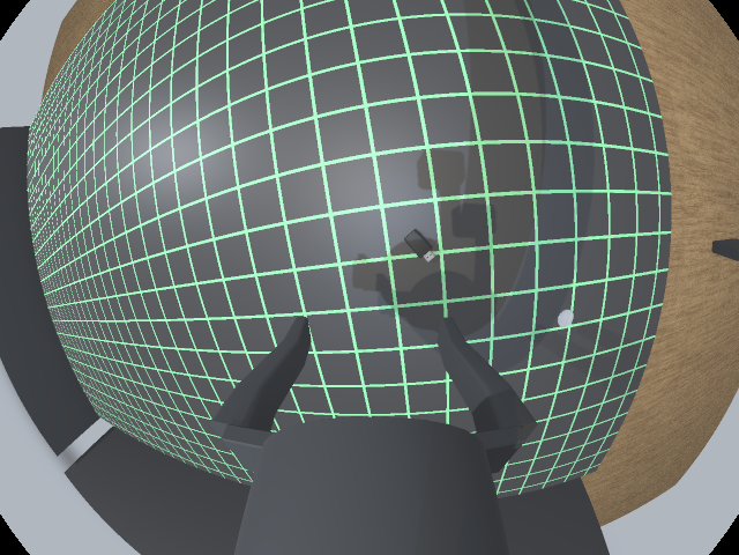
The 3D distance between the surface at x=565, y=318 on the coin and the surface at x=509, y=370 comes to 7.8 cm.
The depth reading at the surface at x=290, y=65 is 19.2 cm.
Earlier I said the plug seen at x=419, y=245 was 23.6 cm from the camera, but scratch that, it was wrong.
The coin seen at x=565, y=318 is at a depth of 21.9 cm.
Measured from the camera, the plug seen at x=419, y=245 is 21.7 cm away.
